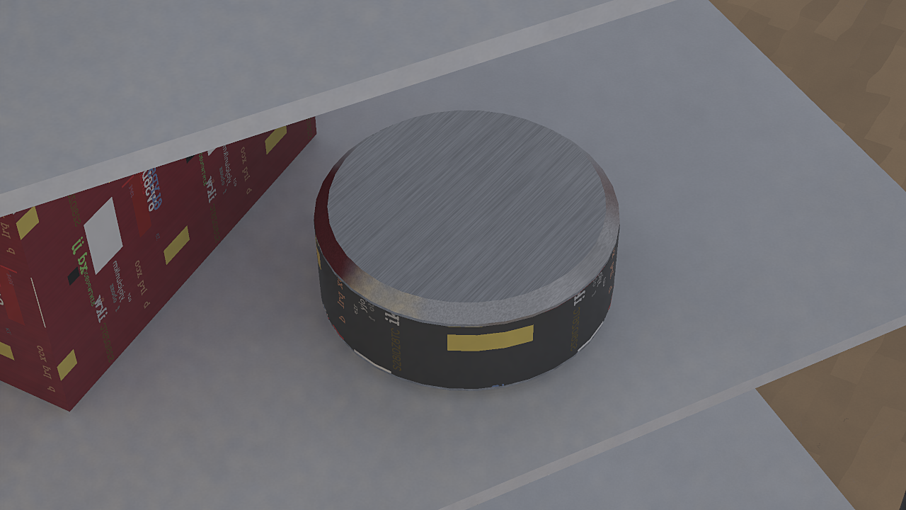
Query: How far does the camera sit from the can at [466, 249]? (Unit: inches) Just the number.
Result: 16.5
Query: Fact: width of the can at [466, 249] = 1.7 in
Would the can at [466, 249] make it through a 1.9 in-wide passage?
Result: yes
